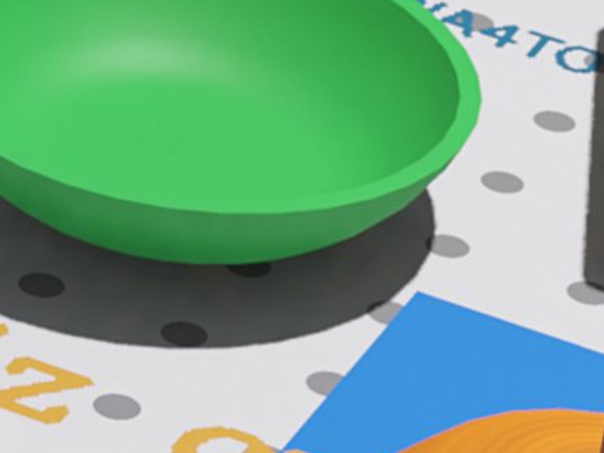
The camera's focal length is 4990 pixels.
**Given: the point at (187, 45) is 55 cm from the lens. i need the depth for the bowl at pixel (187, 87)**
54.7 cm

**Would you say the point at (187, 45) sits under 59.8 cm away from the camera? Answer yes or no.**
Yes

